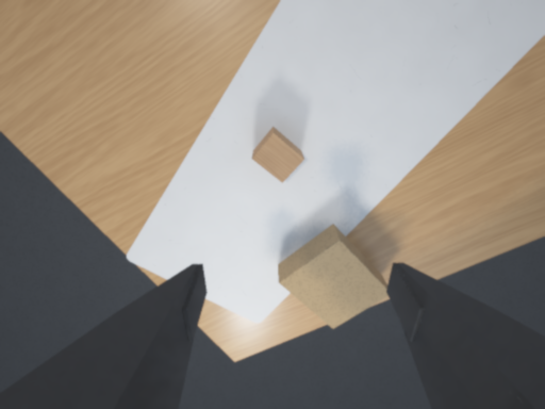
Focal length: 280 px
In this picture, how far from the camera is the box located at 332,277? ~379 mm
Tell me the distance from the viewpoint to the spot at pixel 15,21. ~281 mm
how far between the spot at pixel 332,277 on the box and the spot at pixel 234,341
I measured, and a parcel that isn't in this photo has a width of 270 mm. ~232 mm
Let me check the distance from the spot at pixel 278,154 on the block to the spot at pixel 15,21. ~291 mm
